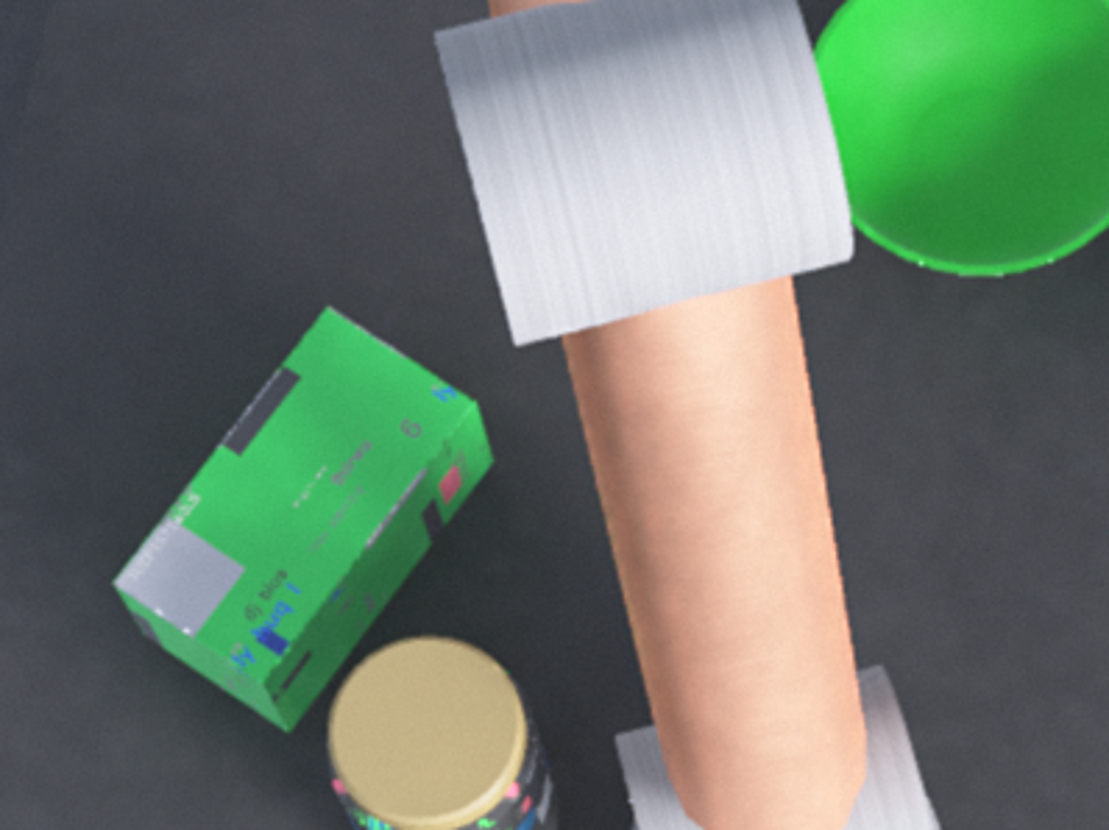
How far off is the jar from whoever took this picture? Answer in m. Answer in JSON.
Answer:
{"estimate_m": 1.39}
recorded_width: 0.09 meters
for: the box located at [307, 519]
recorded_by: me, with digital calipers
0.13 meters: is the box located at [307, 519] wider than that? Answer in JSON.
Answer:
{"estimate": false}
